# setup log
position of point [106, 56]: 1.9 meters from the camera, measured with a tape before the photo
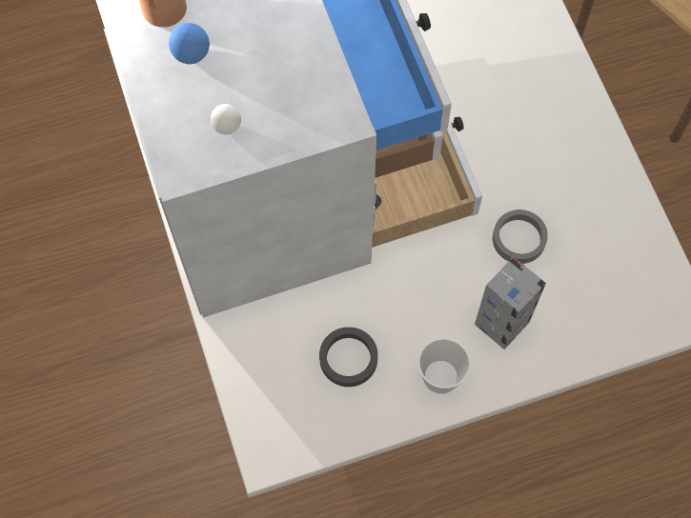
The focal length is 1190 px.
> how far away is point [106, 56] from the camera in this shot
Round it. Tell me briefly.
Along the camera's viewing axis, point [106, 56] is 1.9 meters out.
